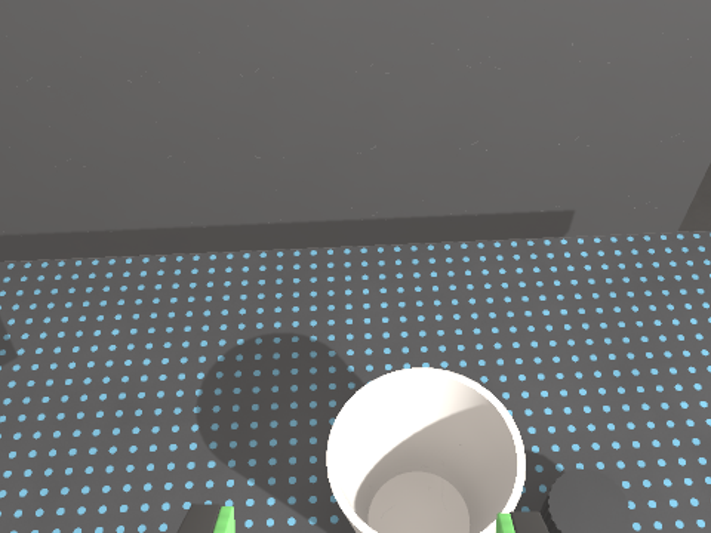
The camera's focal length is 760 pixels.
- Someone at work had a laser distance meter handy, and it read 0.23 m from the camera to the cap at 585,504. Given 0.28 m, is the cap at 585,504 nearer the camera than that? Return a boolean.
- true
